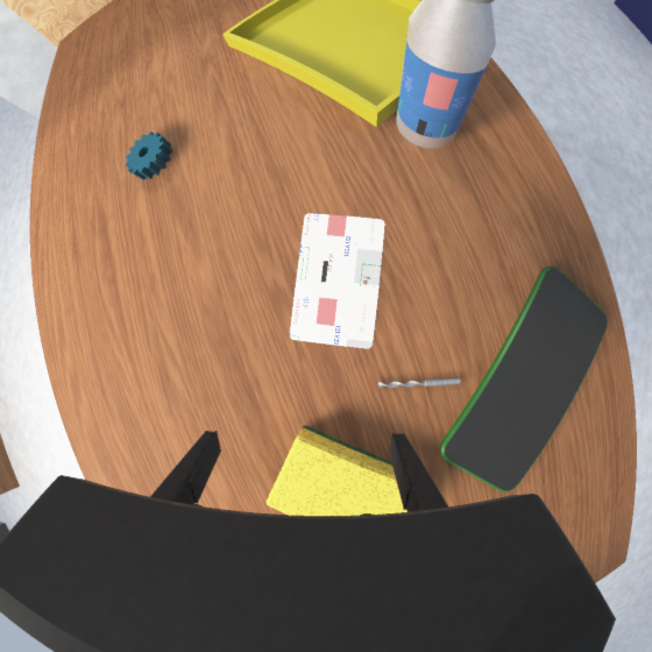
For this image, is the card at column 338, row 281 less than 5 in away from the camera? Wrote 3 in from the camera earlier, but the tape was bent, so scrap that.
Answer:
no
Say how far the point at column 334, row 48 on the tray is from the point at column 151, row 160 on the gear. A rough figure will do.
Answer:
About 7 in, straight-line.
